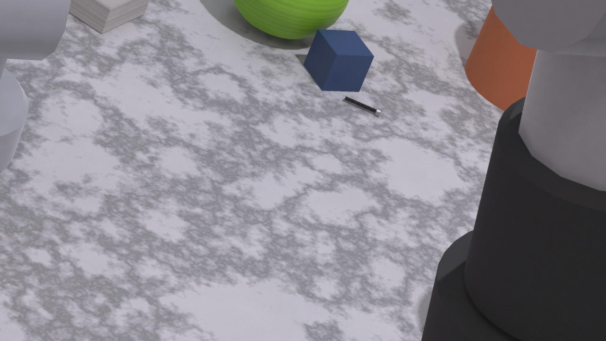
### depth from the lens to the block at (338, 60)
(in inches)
55.8 inches

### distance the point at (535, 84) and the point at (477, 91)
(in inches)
31.8 inches

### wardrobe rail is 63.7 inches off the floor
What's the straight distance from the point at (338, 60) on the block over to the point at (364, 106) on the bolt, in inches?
1.2 inches

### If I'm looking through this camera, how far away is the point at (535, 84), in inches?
27 inches

